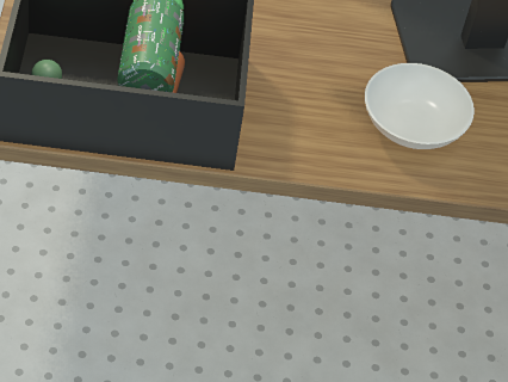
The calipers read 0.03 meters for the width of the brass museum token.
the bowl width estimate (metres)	0.13
